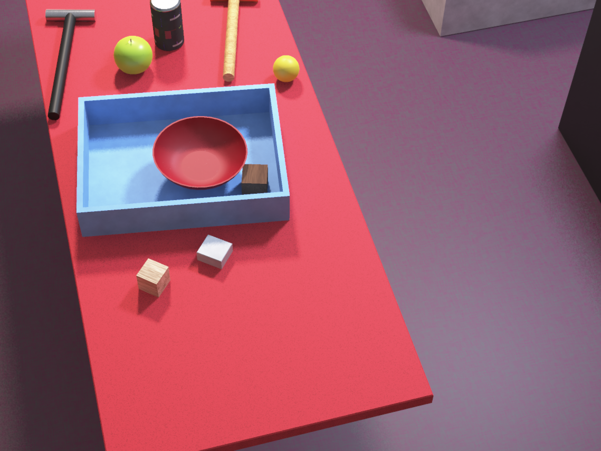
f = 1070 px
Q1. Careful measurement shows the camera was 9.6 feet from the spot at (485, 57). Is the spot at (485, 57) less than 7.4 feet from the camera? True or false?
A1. False.

